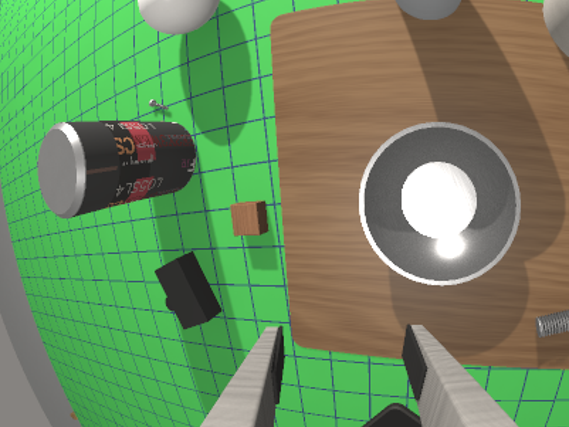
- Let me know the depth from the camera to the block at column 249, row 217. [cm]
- About 26.2cm.
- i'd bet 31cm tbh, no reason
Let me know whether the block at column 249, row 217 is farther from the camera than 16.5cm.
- Yes.
